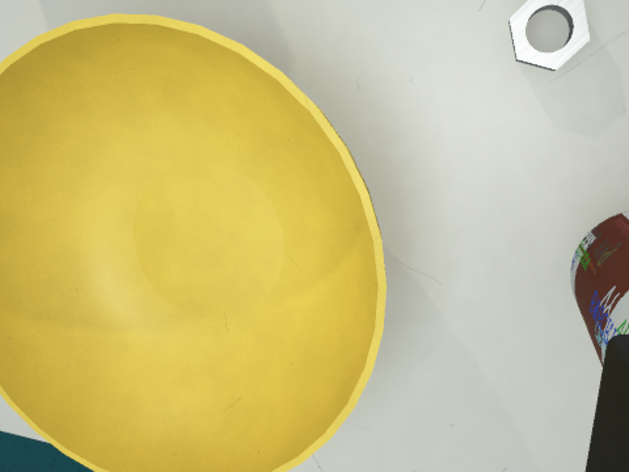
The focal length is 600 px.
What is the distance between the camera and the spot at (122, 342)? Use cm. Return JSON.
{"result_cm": 29.7}
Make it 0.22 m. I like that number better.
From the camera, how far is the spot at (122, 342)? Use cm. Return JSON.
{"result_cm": 29.7}
